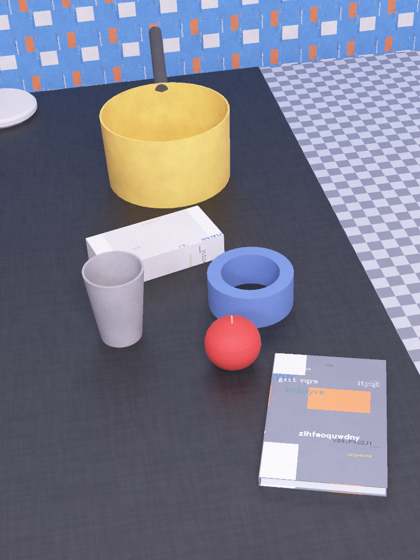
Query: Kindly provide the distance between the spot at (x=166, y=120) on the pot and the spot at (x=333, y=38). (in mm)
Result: Approx. 2440 mm.
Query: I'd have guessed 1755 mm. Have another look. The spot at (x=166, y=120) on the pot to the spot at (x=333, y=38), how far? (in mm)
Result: Approx. 2440 mm.
